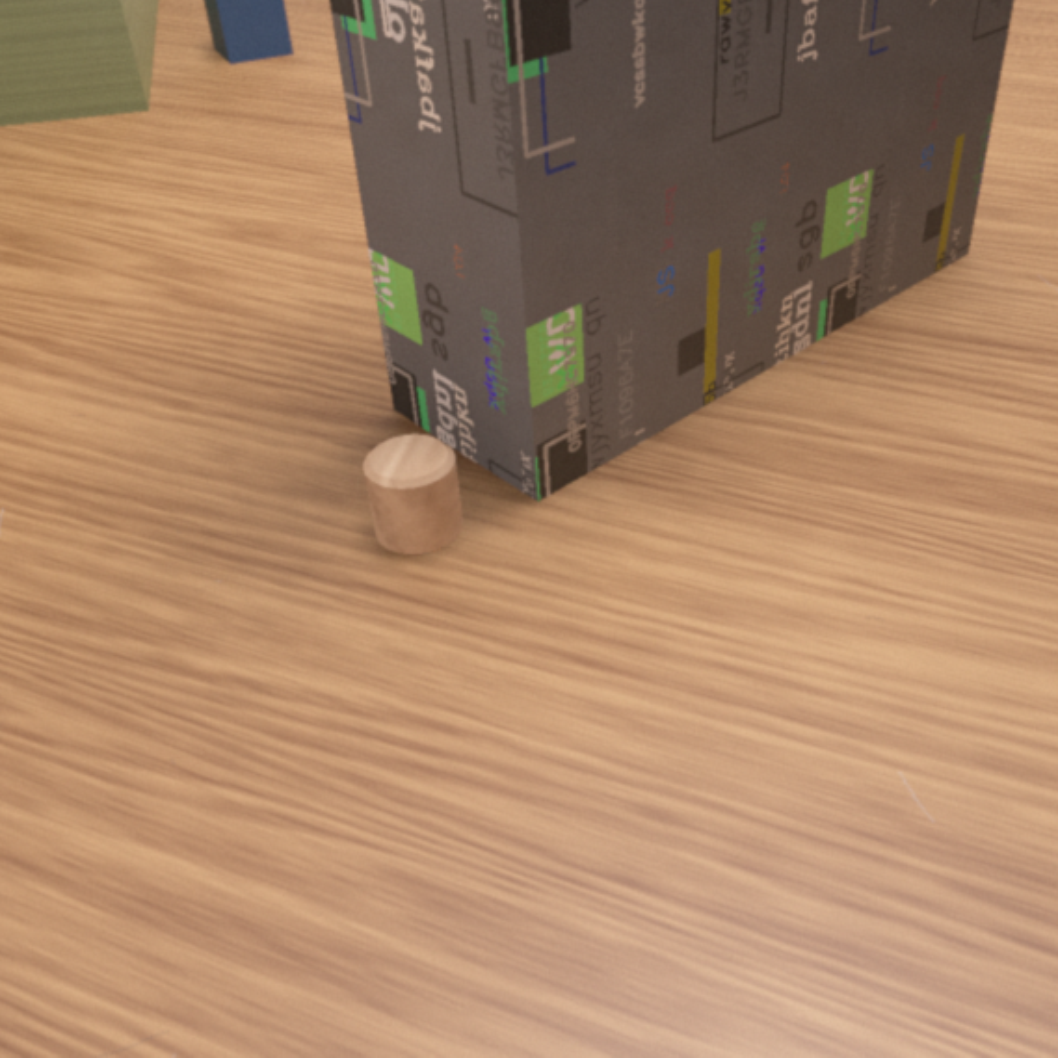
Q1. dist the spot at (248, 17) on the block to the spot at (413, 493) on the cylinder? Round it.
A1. 0.42 m

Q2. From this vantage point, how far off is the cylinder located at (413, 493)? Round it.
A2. 0.26 m

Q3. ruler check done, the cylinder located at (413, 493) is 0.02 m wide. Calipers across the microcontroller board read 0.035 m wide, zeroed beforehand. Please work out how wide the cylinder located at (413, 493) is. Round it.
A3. 0.02 m

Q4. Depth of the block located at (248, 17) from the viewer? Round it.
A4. 0.57 m

